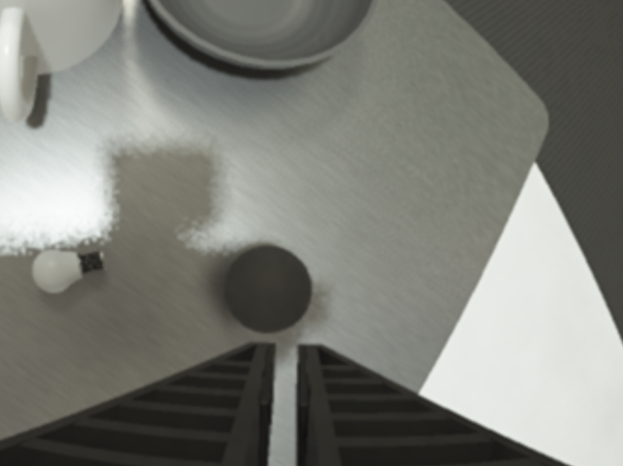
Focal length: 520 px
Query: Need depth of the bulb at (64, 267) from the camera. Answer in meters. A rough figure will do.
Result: 0.22 m.
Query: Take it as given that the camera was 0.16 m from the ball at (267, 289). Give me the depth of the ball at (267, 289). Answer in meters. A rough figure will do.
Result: 0.16 m.
